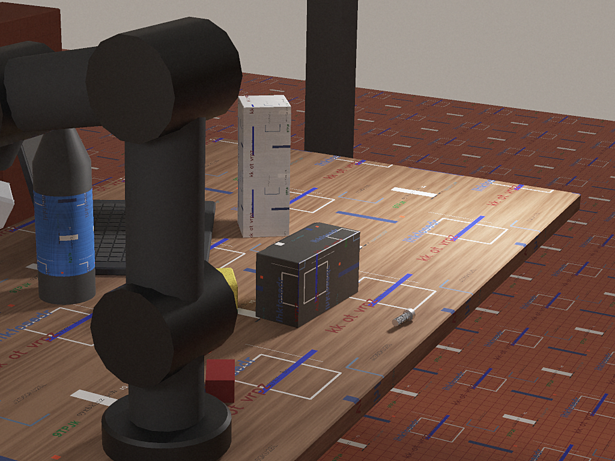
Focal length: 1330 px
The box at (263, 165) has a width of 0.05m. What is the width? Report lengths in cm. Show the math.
Real size ≈ 5.0 cm (from the question)
There's nothing to calculate: the width is 5.0 cm.
